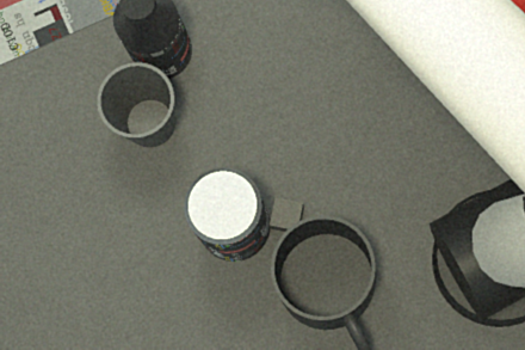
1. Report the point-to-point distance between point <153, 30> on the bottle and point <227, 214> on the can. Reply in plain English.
It's about 0.17 m.
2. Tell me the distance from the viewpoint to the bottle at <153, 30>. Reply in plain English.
Its depth is about 1.4 m.
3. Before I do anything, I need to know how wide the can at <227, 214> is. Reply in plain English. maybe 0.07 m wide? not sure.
The can at <227, 214>: about 0.06 m.
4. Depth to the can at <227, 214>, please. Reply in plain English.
Somewhere near 1.37 m.
